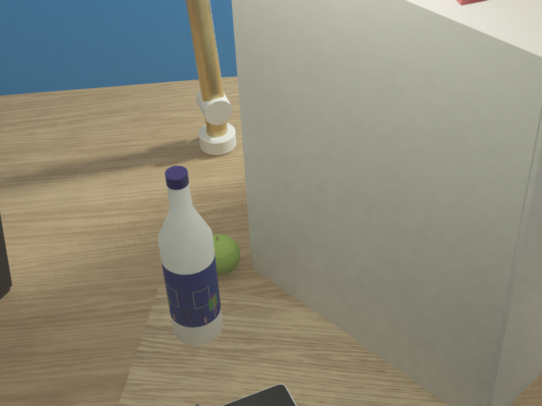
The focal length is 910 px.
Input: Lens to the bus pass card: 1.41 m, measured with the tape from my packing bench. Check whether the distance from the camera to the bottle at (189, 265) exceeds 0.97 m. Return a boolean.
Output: true
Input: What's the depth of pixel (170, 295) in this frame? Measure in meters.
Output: The camera is separated from pixel (170, 295) by 1.3 m.
